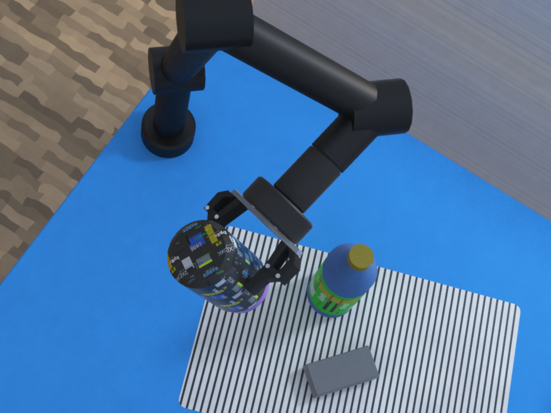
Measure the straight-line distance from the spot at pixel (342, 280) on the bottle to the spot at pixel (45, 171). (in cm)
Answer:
129 centimetres
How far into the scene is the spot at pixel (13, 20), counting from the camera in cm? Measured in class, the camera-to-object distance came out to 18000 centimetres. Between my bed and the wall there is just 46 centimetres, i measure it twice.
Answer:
Roughly 241 centimetres. The 18000 centimetres figure must have the wrong number or unit.
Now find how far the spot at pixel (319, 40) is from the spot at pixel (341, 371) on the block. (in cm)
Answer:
70 centimetres
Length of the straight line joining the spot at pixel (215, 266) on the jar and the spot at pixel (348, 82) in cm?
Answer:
22 centimetres
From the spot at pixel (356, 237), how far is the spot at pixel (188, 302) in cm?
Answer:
25 centimetres
